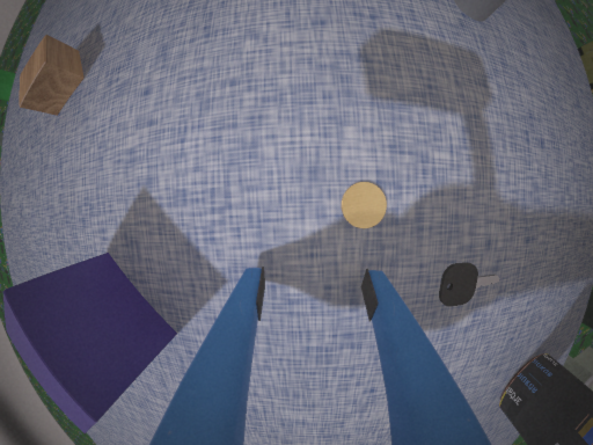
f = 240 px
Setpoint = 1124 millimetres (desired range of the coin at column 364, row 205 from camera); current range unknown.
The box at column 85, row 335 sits 69 millimetres from the camera.
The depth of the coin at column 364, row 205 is 103 millimetres.
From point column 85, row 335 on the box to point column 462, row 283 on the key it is 187 millimetres.
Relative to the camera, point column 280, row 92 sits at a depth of 101 millimetres.
